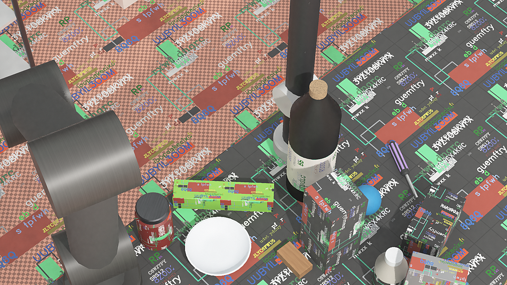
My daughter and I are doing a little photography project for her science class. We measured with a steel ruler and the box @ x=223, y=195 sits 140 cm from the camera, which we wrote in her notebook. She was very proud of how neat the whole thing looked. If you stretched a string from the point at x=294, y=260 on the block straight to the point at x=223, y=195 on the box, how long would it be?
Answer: About 13 cm
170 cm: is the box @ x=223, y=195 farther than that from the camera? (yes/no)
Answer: No
